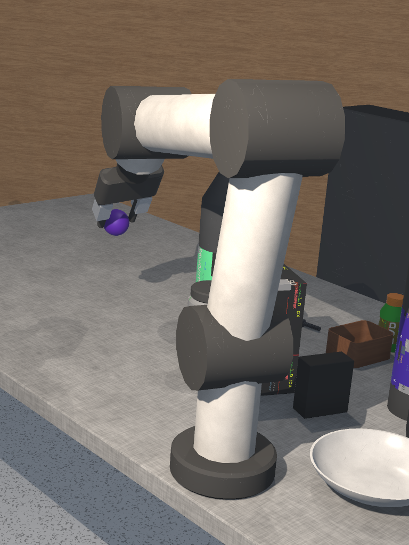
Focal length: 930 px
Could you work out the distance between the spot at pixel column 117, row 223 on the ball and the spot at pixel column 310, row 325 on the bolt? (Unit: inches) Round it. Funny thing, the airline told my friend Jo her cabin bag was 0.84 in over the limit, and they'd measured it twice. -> 15 in
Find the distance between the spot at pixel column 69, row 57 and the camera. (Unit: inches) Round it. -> 155 in
